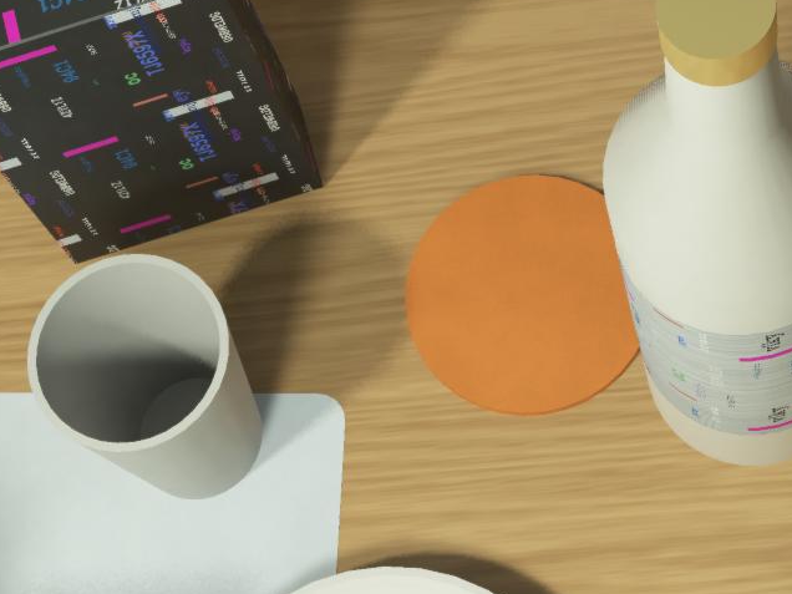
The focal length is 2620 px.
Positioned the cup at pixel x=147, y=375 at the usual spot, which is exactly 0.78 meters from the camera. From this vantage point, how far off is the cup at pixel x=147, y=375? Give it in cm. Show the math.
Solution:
Distance = 78.0 cm (as stated)
So the depth is 78.0 cm.
